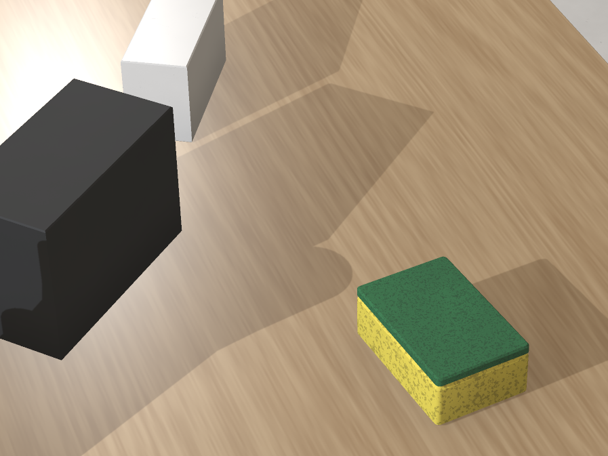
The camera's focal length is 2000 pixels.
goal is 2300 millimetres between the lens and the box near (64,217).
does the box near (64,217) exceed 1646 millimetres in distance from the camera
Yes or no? no
